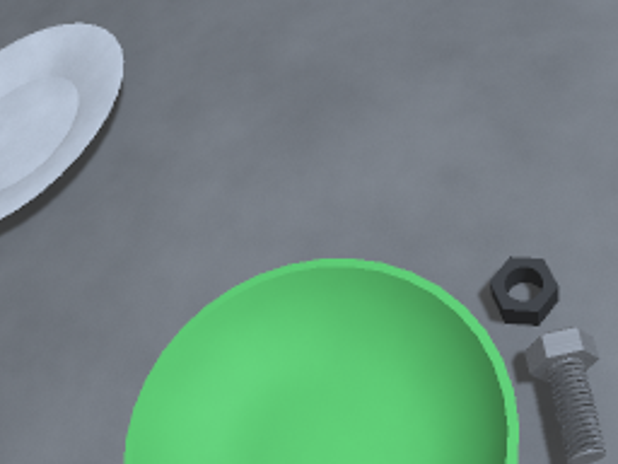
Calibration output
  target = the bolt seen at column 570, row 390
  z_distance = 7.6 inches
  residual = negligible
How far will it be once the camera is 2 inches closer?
5.6 inches.
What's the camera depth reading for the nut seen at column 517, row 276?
Around 9 inches.
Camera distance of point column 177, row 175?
Around 12.2 inches.
